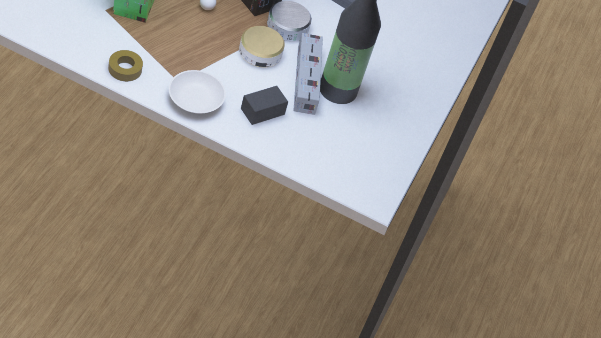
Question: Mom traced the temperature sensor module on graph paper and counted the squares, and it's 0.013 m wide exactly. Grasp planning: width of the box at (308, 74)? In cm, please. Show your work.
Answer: Depth: about 222.9 cm
Endpoints: (296, 73), (320, 74)
Span in the image = sqrt((320 - 296)^2 + (74 - 73)^2) = 24 px
Focal length: about 1180 px
Actual span = depth * span in the image / focal length = 222.9 * 24 / 1180 = 4.5 cm
